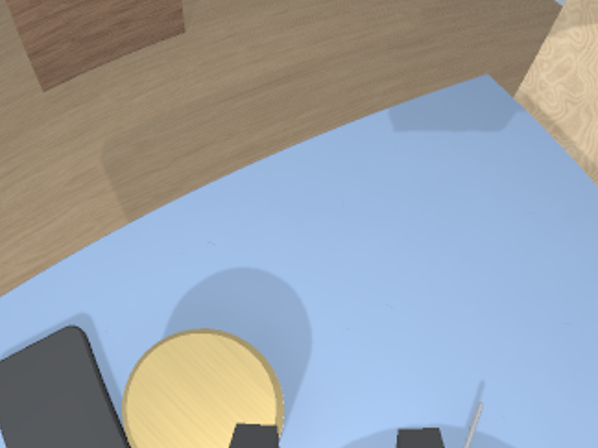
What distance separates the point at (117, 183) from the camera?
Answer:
1.1 m
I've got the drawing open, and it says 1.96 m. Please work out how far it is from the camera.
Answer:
1.96 m
